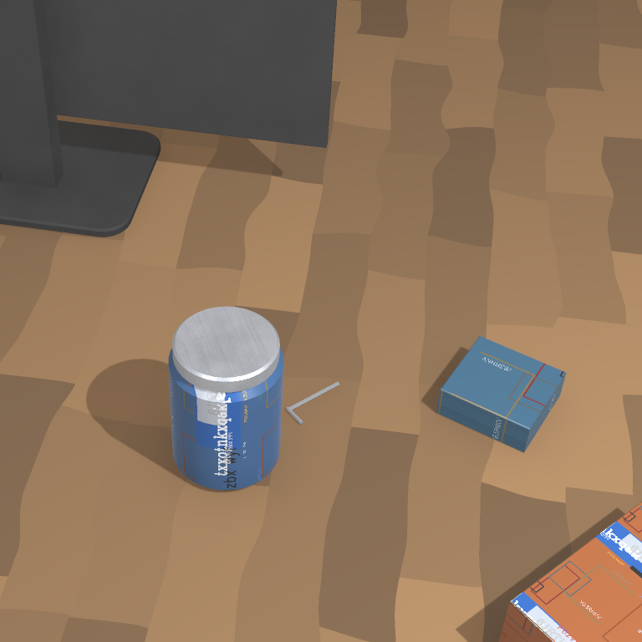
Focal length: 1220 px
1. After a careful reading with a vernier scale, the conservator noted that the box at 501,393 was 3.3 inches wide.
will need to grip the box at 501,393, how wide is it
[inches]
3.3 inches
